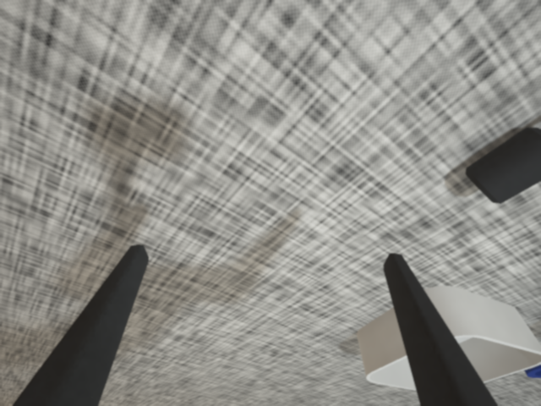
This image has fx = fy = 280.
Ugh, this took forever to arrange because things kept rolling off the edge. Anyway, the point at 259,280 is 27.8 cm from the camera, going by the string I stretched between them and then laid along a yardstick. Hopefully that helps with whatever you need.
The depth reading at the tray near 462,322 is 25.3 cm.
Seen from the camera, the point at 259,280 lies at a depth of 27.8 cm.
